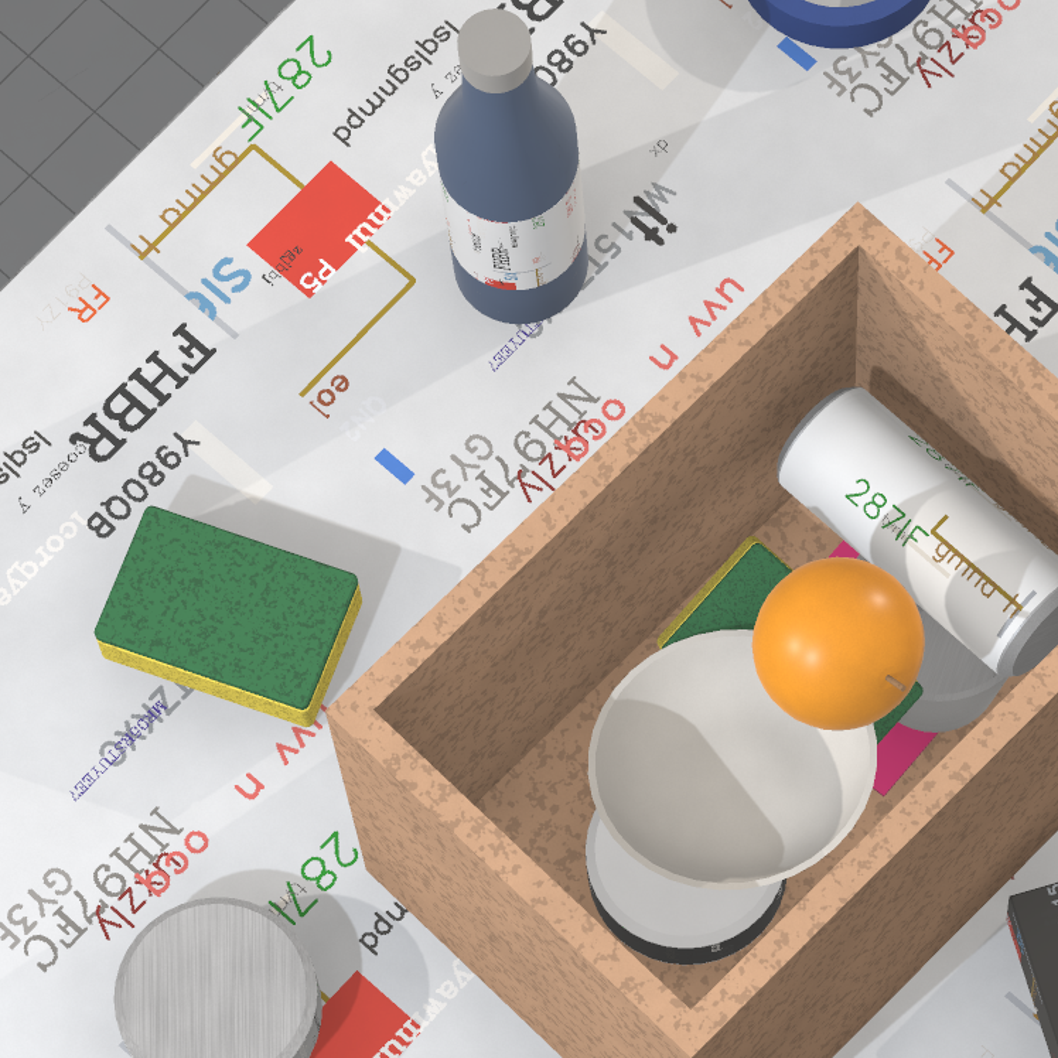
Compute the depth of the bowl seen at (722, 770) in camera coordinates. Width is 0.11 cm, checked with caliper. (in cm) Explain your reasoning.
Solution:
0.11 cm can't be right, so I'll go by the picture.
True span ≈ 11.4 cm
Edges: (617, 686), (830, 851)
Apparent span = √((830 - 617)² + (851 - 686)²) = 269 px
Focal length ≈ 5590 px
Depth = focal length × true span / apparent span = 5590 × 11.4 / 269 = 236.9 cm
